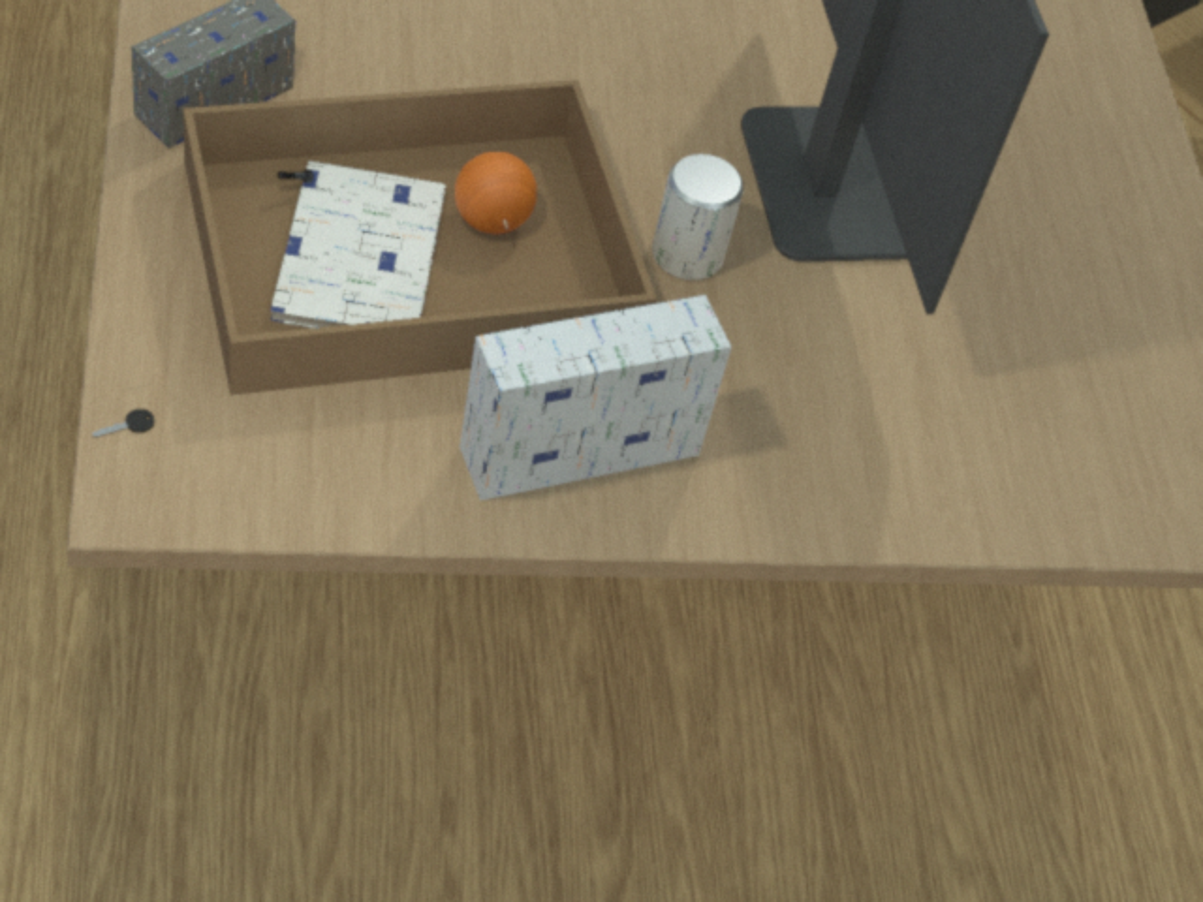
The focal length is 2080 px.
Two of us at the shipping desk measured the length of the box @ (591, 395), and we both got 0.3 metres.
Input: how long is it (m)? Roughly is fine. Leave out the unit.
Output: 0.3
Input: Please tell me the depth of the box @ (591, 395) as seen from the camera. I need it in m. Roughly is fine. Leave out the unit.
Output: 2.3
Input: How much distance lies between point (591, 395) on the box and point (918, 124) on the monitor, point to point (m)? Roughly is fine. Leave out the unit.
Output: 0.5
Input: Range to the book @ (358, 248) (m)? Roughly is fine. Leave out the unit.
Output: 2.6
